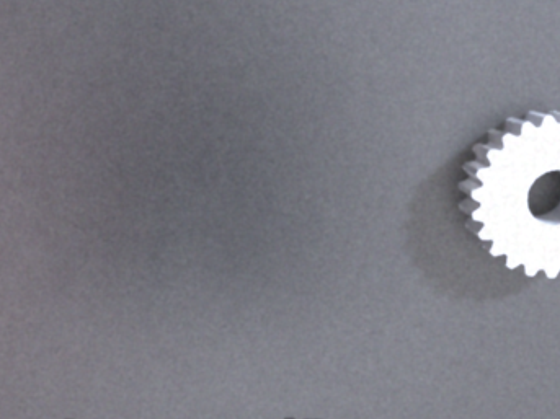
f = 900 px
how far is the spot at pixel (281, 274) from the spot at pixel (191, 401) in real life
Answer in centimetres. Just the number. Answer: 3.1
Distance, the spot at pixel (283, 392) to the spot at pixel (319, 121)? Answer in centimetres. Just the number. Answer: 5.3
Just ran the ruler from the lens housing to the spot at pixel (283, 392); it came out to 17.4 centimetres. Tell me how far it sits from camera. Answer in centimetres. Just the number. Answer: 17.4
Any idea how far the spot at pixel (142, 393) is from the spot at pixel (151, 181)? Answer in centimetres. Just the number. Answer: 4.2
